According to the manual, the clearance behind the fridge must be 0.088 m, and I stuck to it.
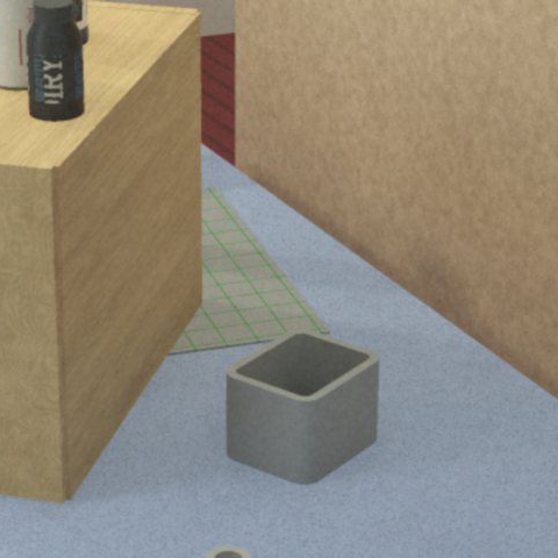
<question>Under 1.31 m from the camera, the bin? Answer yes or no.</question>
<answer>No</answer>
